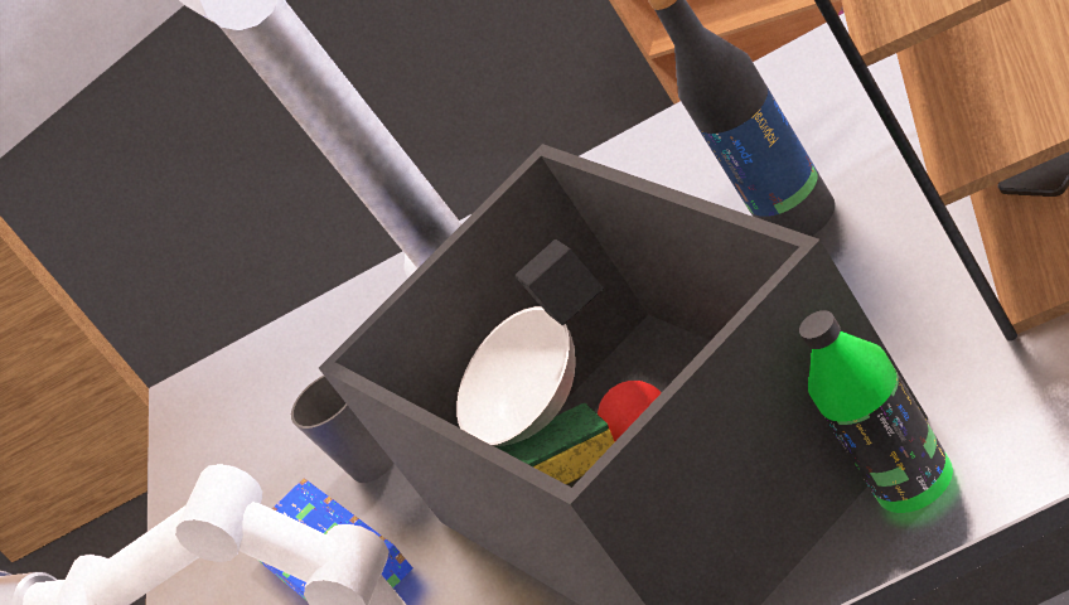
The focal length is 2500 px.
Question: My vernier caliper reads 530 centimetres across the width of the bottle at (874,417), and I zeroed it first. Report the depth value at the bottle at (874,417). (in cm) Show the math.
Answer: 530 centimetres can't be right, so I'll go by the picture.
Physical size ≈ 6.8 cm
Edges: (834, 431), (906, 386)
Size in pixels = sqrt((906 - 834)^2 + (431 - 386)^2) = 85 px
Depth = focal length * physical size / size in pixels = 2500 * 6.8 / 85 = 200.0 cm
